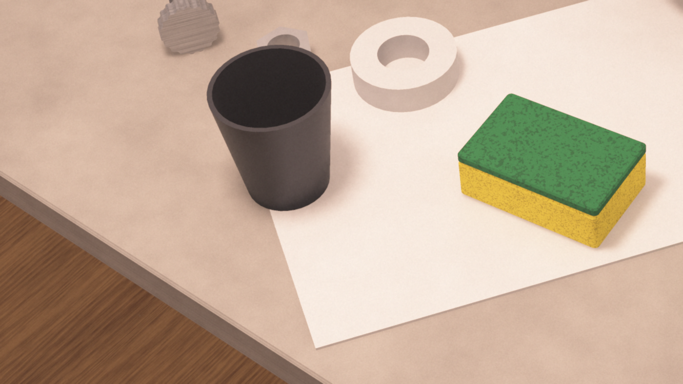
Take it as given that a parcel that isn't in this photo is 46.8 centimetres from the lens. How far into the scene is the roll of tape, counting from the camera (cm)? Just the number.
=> 98.8
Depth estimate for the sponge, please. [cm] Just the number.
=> 90.6
